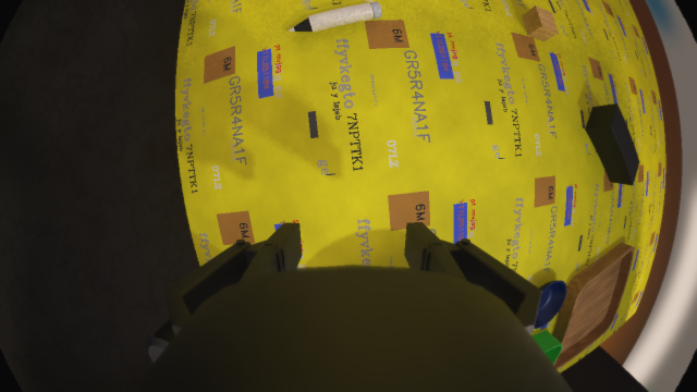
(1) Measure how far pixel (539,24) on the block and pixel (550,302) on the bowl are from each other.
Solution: Around 359 mm.
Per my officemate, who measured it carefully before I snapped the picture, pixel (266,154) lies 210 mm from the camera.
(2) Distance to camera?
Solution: 210 mm.
